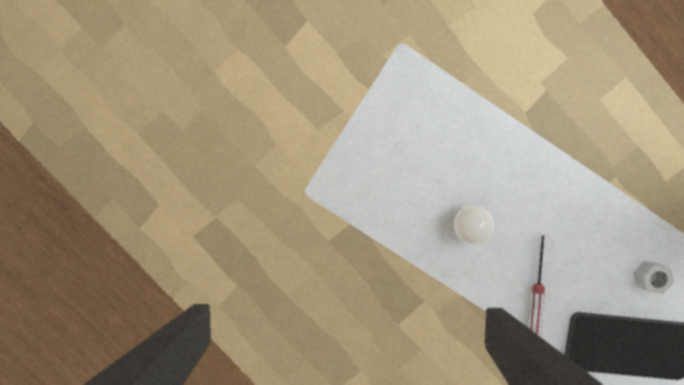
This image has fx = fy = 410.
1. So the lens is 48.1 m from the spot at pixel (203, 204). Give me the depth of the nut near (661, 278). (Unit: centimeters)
48.5cm
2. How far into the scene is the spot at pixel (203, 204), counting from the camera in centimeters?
It looks closer to 48.1cm, so I'd double-check that 48.1 m.
